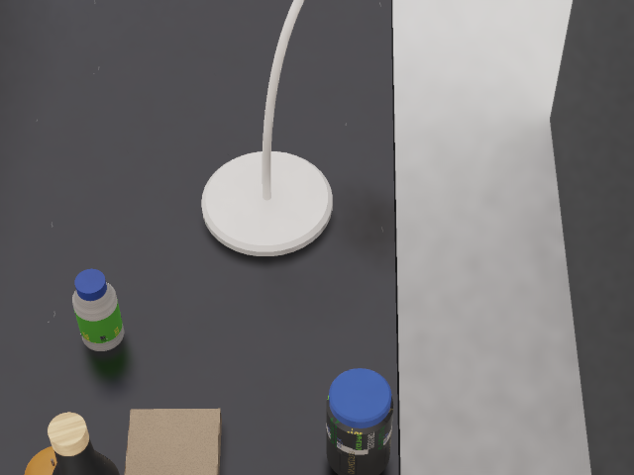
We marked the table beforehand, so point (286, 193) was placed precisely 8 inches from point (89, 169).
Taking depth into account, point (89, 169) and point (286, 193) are 8 inches apart.
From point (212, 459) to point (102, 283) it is 7 inches.
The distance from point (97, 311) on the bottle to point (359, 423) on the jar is 10 inches.
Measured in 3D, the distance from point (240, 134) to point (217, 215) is 5 inches.
